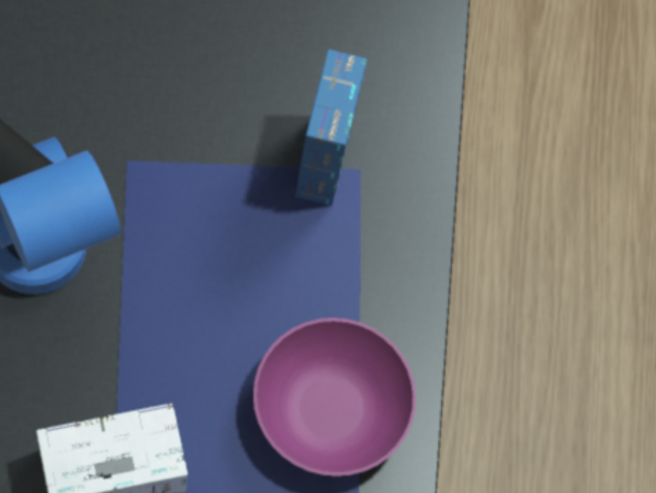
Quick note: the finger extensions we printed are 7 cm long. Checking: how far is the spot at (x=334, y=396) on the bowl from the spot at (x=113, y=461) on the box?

about 23 cm

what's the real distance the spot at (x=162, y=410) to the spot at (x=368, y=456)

about 20 cm

